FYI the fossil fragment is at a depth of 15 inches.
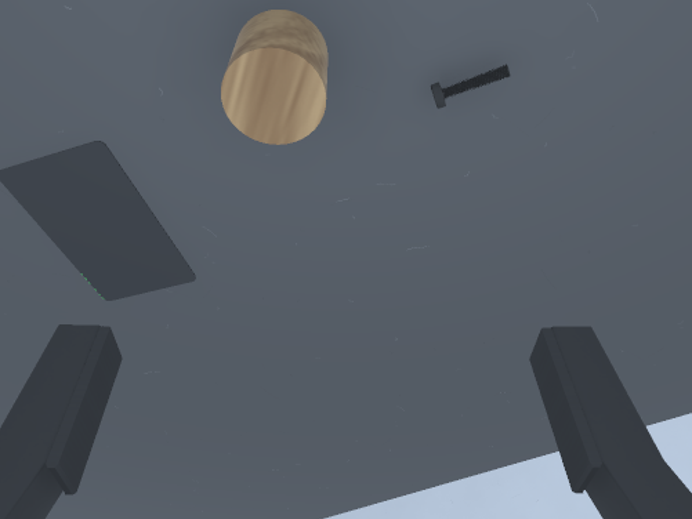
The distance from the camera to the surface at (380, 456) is 16.2 inches.
